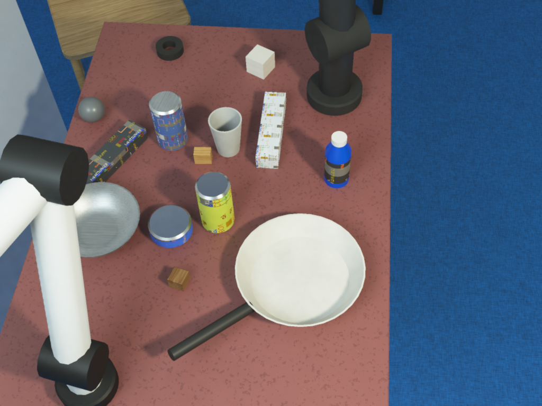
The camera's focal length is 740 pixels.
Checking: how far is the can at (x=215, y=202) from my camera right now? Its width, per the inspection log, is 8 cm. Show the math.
True size ≈ 8.0 cm (your figure)
Endpoints: (198, 204), (232, 200)
Size in the image = sqrt((232 - 198)^2 + (204 - 200)^2) = 34 px
Distance = focal length * true size / size in the image = 740 * 8.0 / 34 = 174.1 cm
